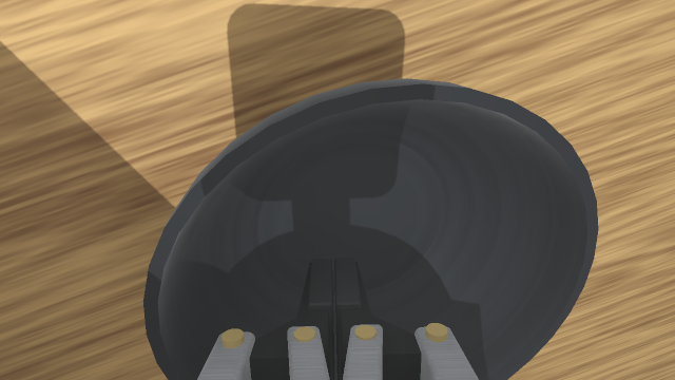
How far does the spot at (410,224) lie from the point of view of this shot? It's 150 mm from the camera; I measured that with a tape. 150 mm.
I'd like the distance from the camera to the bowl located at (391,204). ~144 mm.
